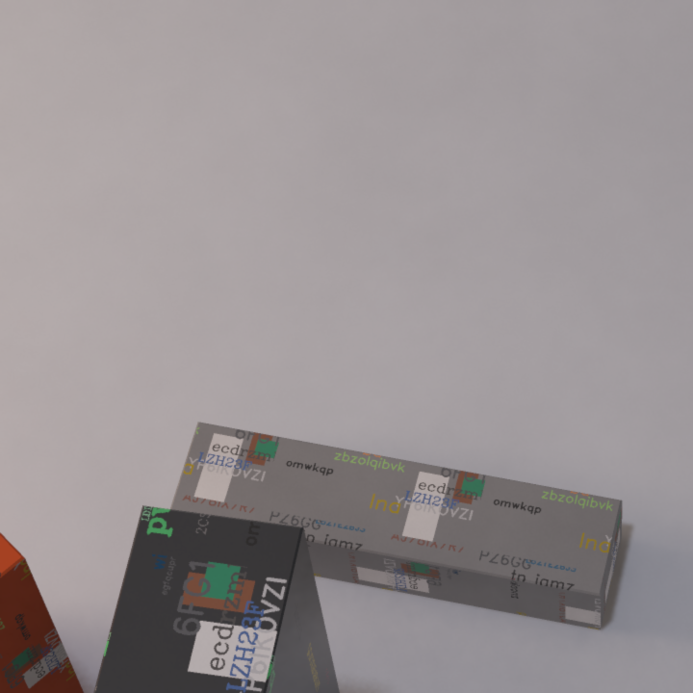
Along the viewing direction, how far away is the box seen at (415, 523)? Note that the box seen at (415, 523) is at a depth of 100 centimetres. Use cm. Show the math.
Depth ≈ 100.0 cm (from the question)
Answer: 100.0 cm
